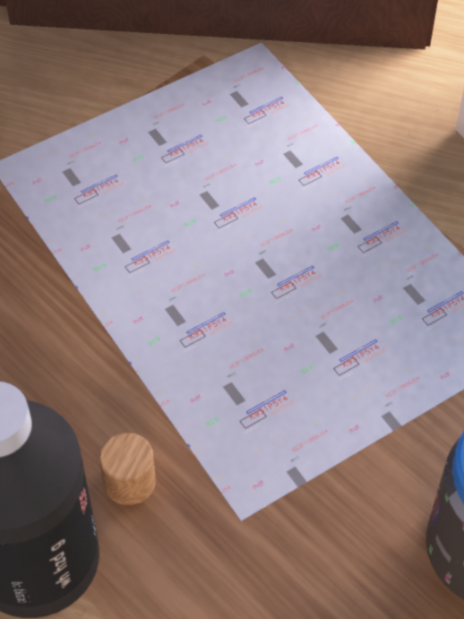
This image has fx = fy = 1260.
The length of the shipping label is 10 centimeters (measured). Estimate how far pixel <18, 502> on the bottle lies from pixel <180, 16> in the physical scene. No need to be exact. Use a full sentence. Measured in 3D, the distance from pixel <18, 502> on the bottle to pixel <180, 16> is 43 centimeters.
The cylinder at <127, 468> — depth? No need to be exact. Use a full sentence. The cylinder at <127, 468> is at a depth of 65 centimeters.
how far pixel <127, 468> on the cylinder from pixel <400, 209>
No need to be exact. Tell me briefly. Straight-line distance, pixel <127, 468> on the cylinder to pixel <400, 209>: 26 centimeters.
